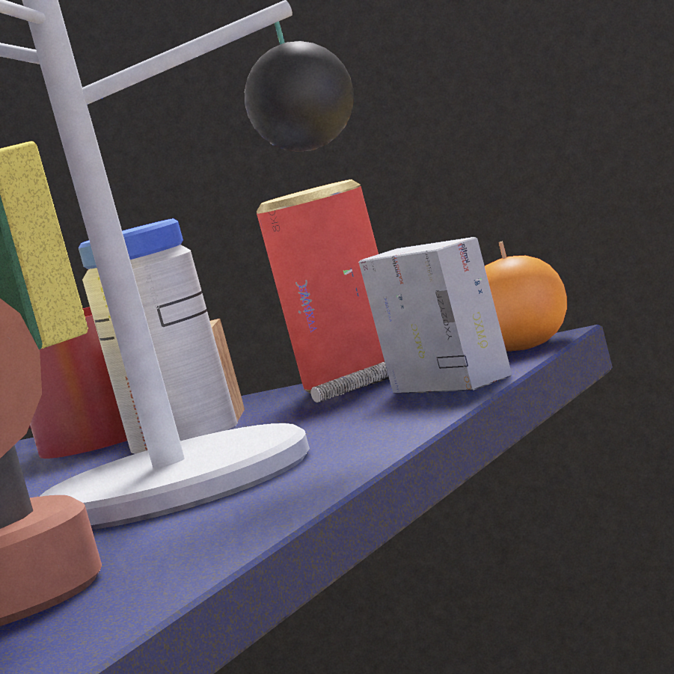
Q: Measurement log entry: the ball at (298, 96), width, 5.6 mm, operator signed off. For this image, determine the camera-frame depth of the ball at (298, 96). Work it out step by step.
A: 5.6 mm can't be right, so I'll go by the picture.
True size ≈ 5.6 cm
Edge pixels: (244, 96), (353, 96)
Size in pixels = 353 − 244 = 109 px
Focal length ≈ 2080 px
Distance = focal length × true size ÷ size in pixels = 2080 × 5.6 ÷ 109 = 106.9 cm
